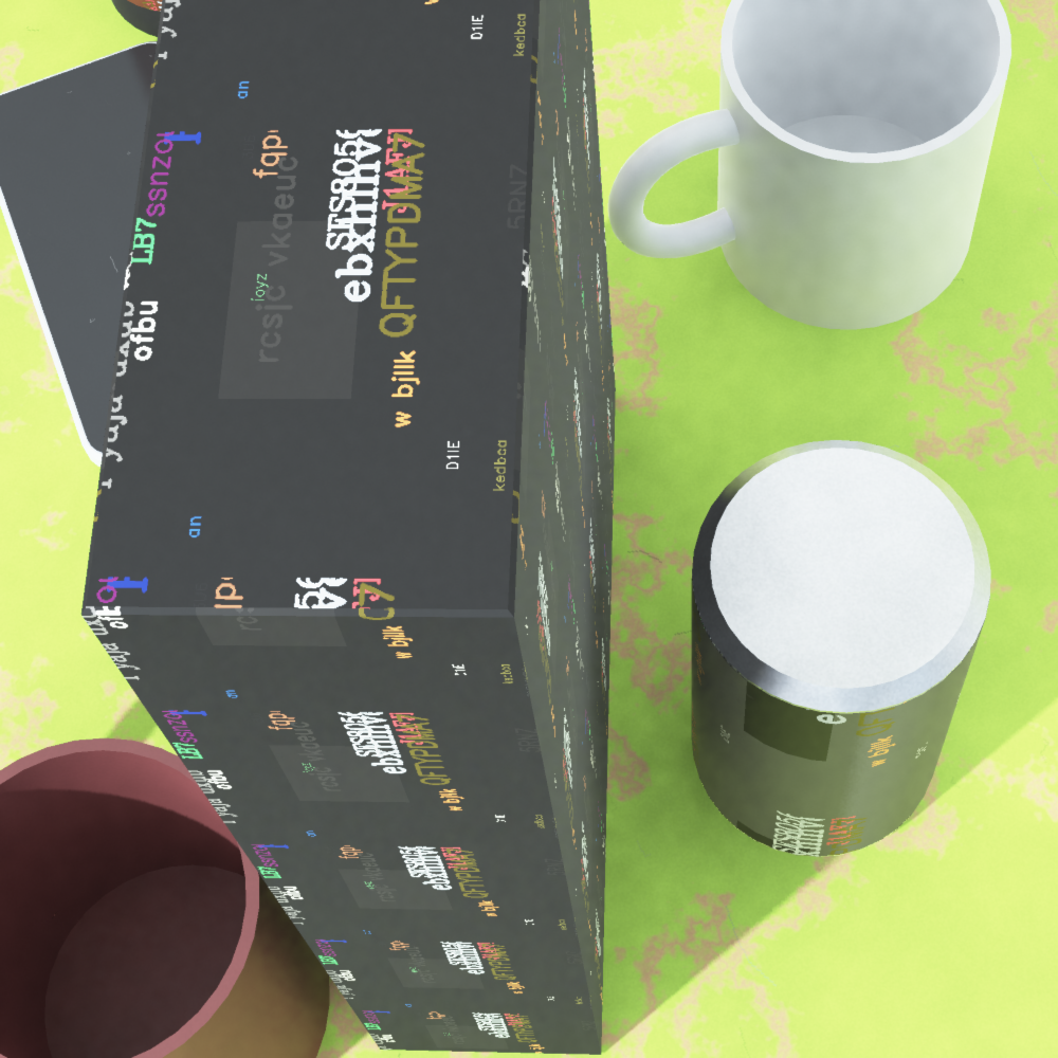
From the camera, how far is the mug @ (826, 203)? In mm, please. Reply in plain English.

Maybe 575 millimetres.

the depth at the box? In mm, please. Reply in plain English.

It's roughly 285 millimetres from the lens.

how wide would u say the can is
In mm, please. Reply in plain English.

Close to 65 millimetres.

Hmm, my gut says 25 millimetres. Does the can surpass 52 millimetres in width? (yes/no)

Yes

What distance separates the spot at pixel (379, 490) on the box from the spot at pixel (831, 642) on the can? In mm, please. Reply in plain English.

Straight line: 199 millimetres.

